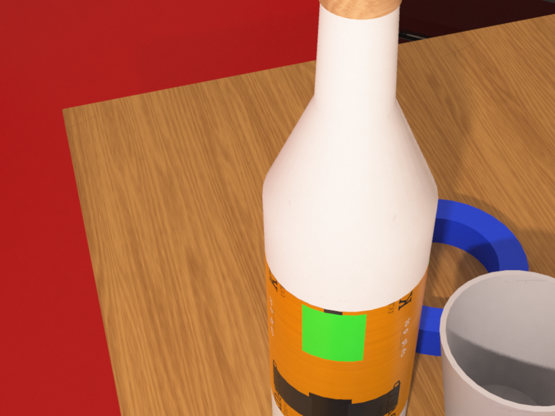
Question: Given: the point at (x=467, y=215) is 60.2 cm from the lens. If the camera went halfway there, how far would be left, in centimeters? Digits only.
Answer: 30.1

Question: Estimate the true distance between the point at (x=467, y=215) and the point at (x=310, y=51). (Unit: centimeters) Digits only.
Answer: 140.2

